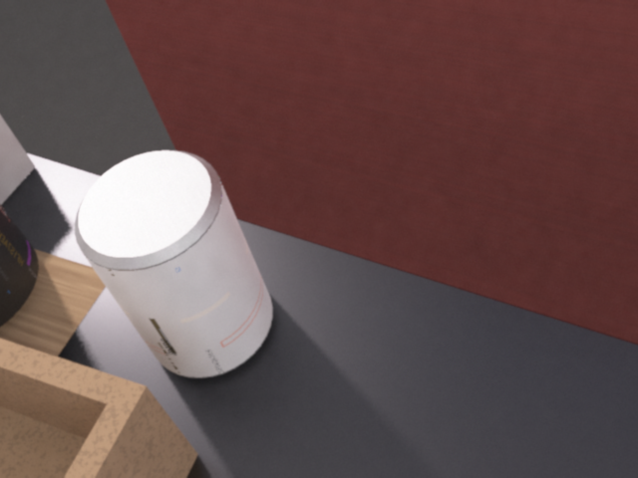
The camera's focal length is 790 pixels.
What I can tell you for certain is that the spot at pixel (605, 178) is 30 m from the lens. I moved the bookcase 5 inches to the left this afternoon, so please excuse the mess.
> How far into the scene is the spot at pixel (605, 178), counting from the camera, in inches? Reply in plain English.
That 30 m doesn't fit this picture. I'd estimate 30 inches.
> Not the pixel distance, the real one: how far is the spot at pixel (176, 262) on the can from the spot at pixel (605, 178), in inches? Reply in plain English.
Looks like 22 inches.
